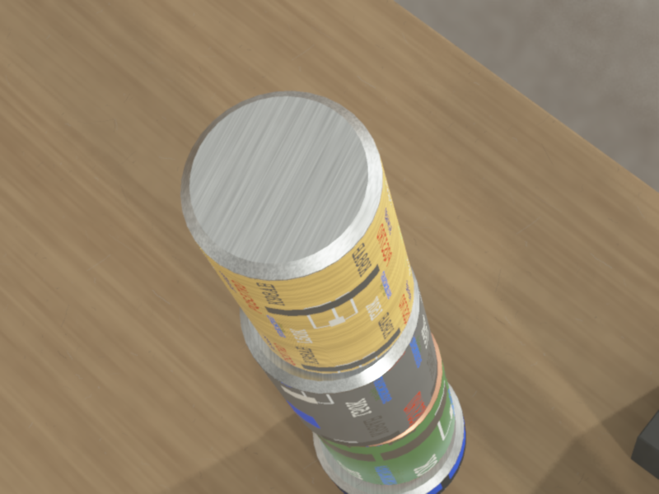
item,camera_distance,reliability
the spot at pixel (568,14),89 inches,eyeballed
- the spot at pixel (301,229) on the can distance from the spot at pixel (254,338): 5 inches.
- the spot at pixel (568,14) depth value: 51 inches.
